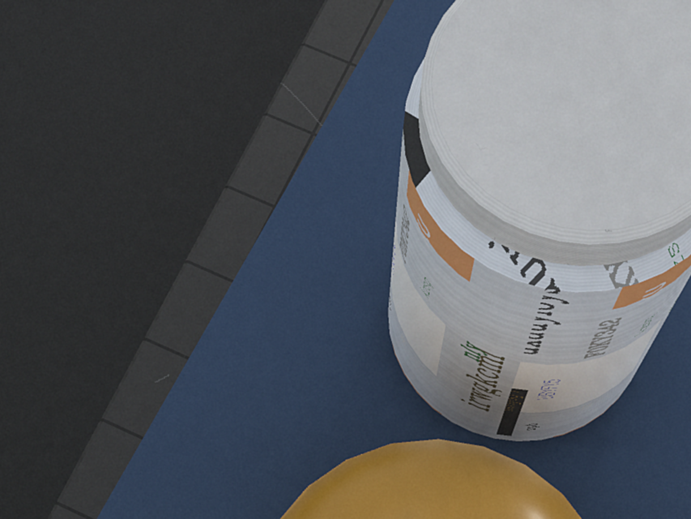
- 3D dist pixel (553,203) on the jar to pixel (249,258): 6 inches
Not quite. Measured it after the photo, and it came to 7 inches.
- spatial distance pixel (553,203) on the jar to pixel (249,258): 7 inches
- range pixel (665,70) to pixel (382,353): 7 inches
